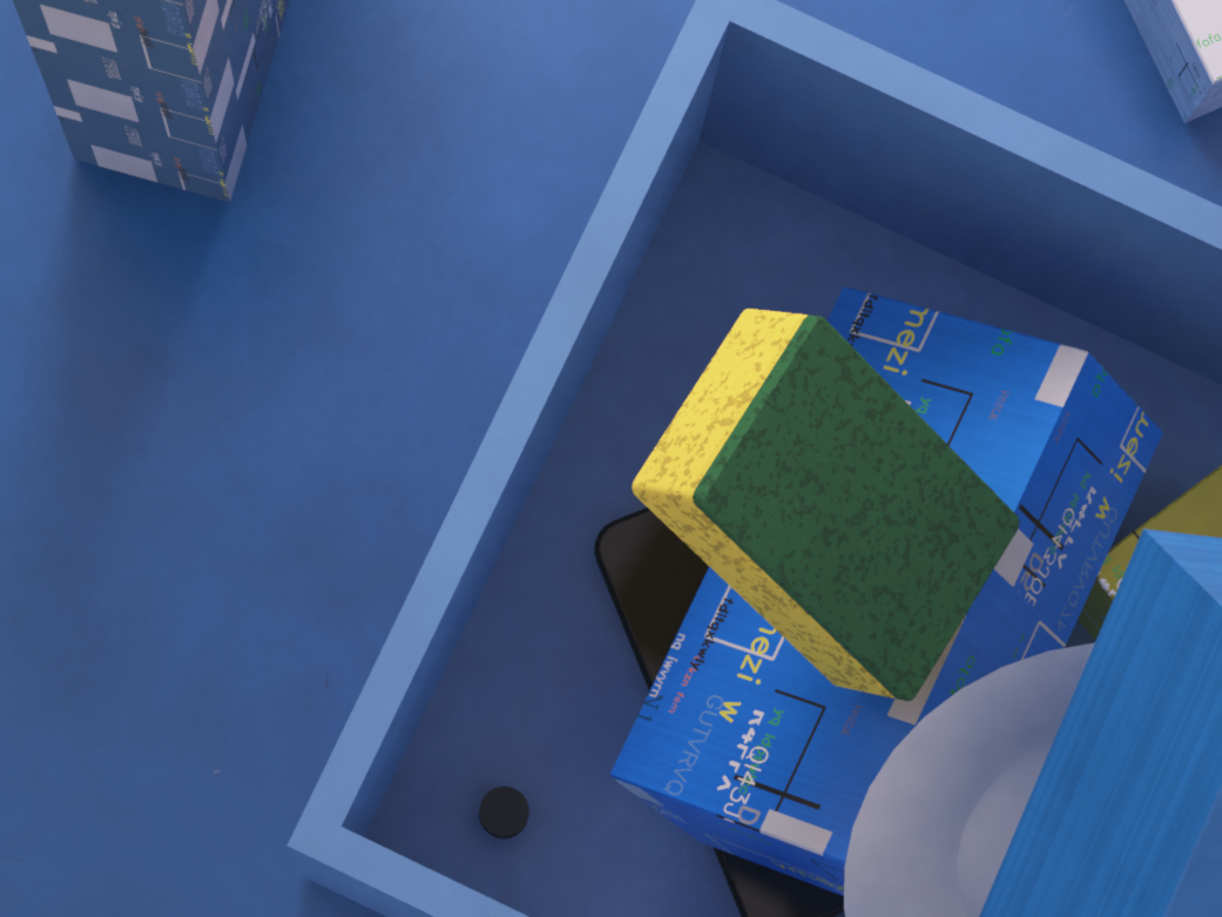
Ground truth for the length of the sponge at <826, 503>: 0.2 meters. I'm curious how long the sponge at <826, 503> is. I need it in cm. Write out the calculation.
True span = 20.0 cm (your figure)
No estimate is needed, so the answer is 20.0 cm.
